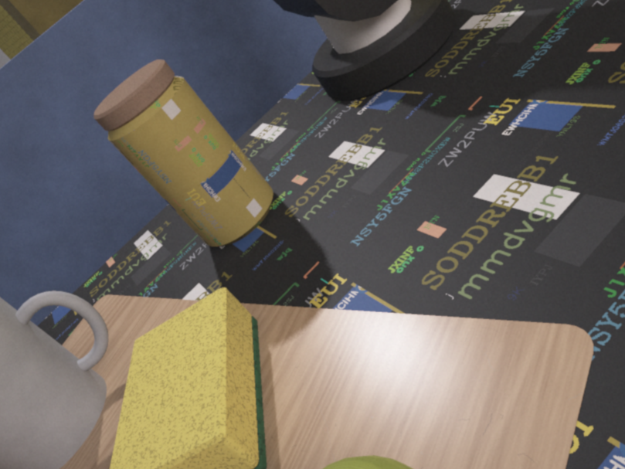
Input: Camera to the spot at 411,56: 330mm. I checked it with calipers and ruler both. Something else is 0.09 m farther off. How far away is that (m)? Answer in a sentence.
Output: Going by the figure you gave, it's 0.42 m.
